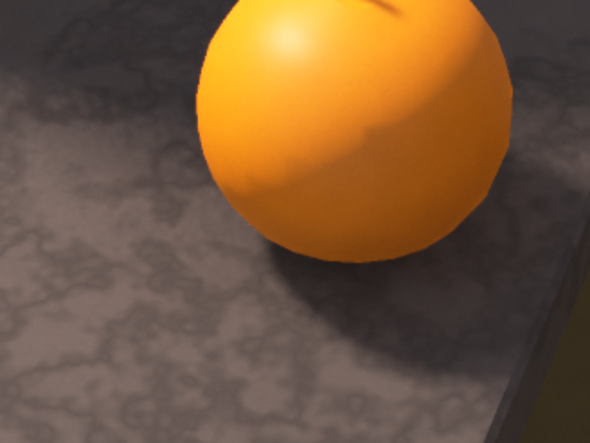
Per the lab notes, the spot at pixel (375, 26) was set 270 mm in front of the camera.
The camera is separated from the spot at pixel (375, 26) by 270 mm.
